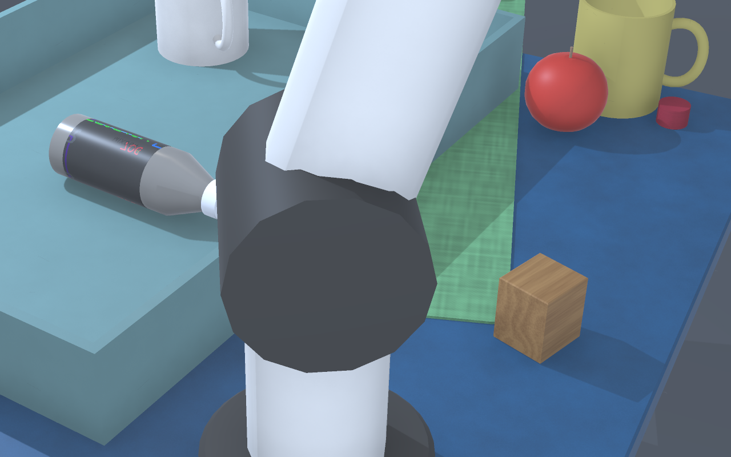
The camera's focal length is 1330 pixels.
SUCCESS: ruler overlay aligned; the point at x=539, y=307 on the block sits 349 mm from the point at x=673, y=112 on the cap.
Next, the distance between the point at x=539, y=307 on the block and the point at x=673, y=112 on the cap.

I get 349 mm.

